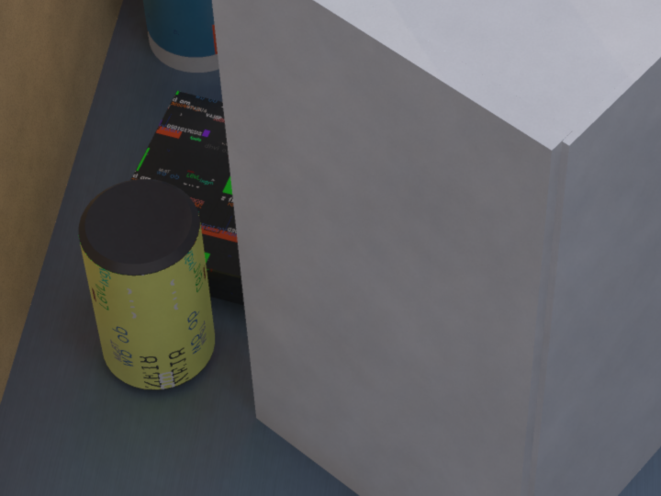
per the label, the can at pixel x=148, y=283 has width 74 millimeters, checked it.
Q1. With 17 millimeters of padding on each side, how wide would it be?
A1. Going by the figure you gave, it's 108 millimeters.

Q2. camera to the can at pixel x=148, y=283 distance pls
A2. 1239 millimeters from the camera.

